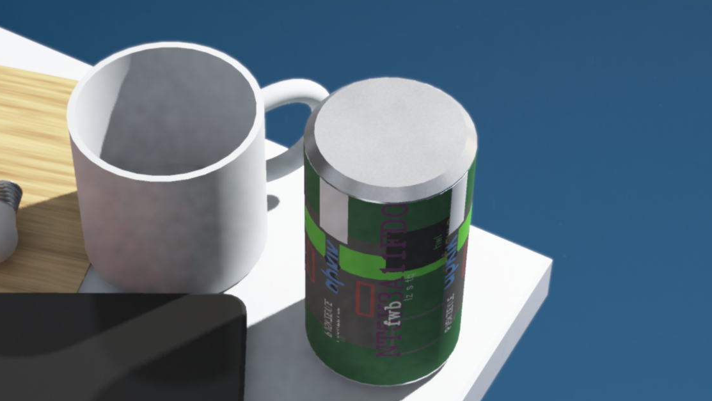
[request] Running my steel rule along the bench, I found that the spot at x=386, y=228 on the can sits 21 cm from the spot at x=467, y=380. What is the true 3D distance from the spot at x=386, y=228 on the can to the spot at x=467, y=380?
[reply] 21 cm
